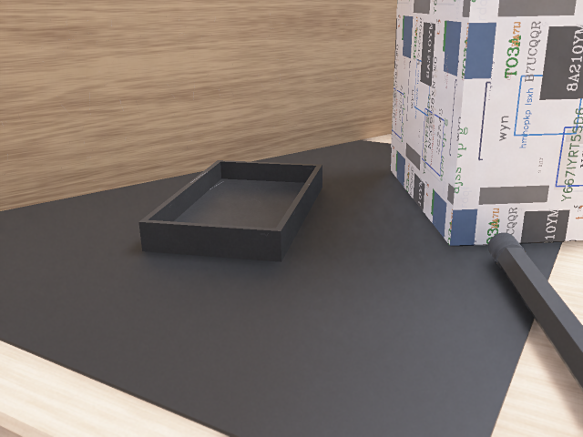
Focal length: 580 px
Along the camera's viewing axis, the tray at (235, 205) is 27 centimetres out.
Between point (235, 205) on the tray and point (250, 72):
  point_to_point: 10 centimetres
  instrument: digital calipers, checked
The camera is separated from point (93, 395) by 14 centimetres.
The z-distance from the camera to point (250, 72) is 33 centimetres.
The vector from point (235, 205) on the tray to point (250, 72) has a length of 10 centimetres.
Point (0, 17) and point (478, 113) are 20 centimetres apart.
